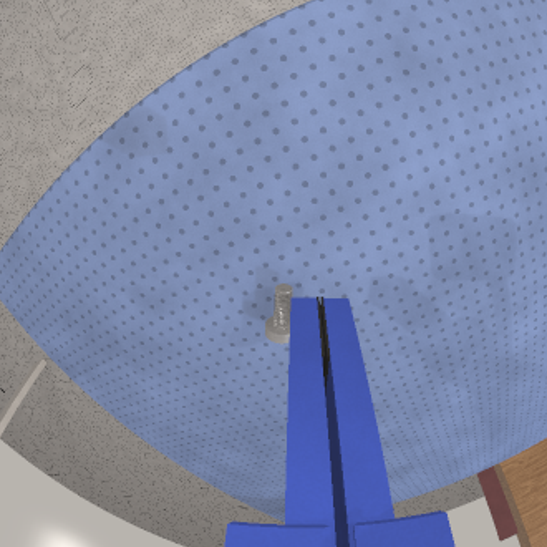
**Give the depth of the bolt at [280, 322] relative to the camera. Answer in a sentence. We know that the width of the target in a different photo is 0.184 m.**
Measured from the camera, the bolt at [280, 322] is 0.216 m away.

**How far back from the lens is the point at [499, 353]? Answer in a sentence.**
Seen from the camera, the point at [499, 353] lies at a depth of 0.248 m.

